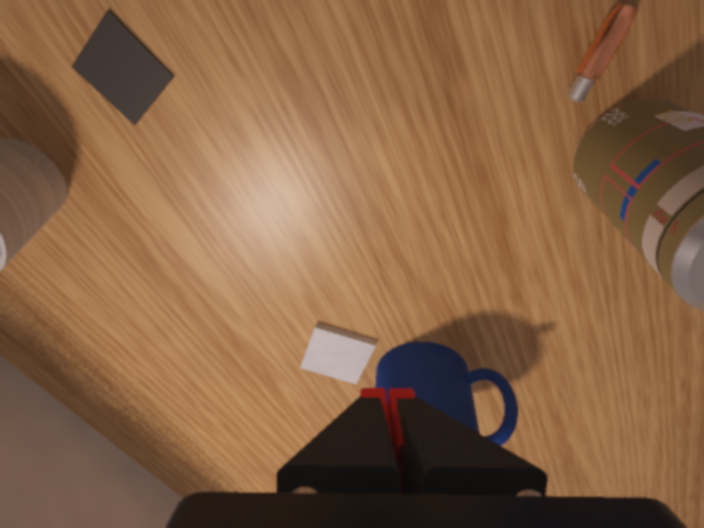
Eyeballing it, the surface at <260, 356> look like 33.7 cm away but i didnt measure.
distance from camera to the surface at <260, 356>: 39.6 cm
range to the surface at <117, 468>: 51.4 cm
